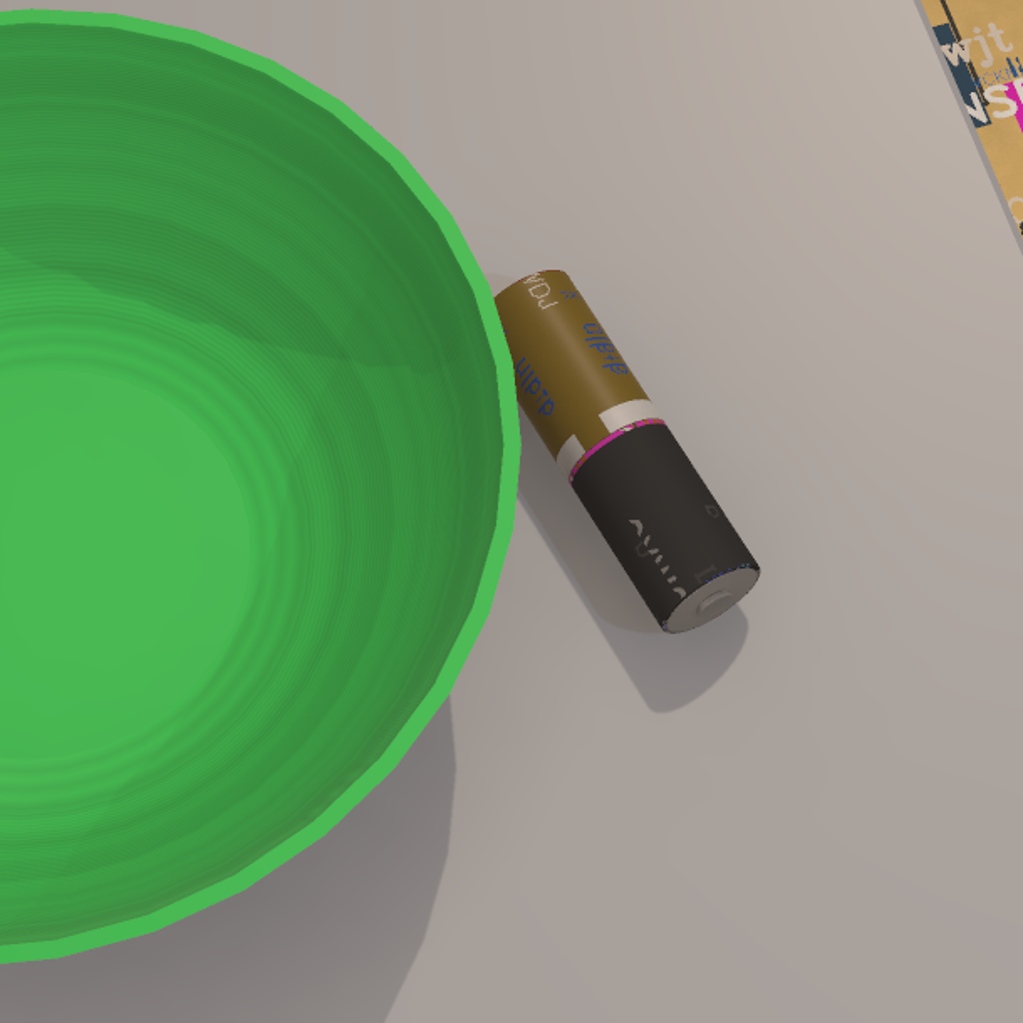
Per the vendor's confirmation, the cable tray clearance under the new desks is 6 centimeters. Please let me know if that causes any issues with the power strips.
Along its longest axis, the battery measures 7 centimeters.
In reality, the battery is 2 centimeters wide.
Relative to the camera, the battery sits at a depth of 60 centimeters.
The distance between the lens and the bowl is 62 centimeters.
